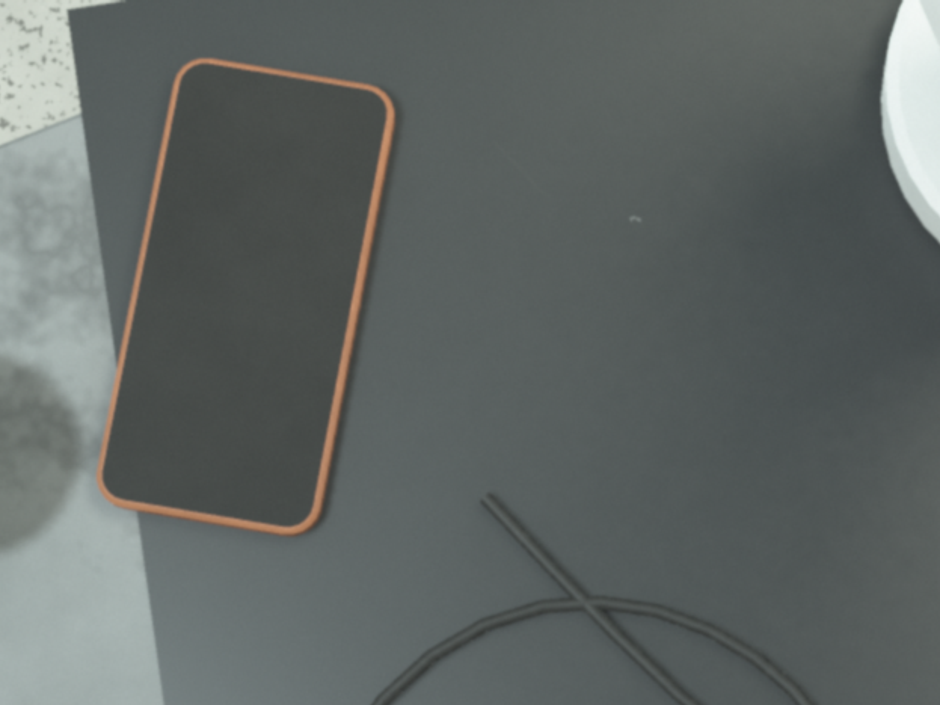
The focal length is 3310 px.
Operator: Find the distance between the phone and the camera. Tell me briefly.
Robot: About 44.1 inches.
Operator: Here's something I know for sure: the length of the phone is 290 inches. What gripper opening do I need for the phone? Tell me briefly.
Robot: Somewhere near 3 inches.
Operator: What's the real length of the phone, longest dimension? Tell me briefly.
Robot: 290 inches can't be right. It looks like about 6.2 inches.
